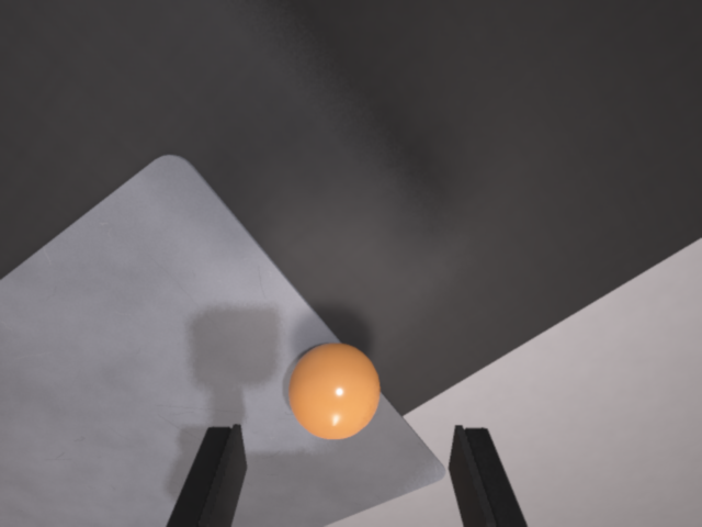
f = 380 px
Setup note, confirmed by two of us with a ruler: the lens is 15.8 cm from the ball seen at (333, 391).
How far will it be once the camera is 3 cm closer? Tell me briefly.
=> That comes to 12.8 cm.
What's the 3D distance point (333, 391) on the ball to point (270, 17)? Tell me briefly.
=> It comes to 14.3 cm.
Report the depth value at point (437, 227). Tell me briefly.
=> Depth: 16.7 cm.
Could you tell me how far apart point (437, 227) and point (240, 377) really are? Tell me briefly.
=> I get 12.9 cm.
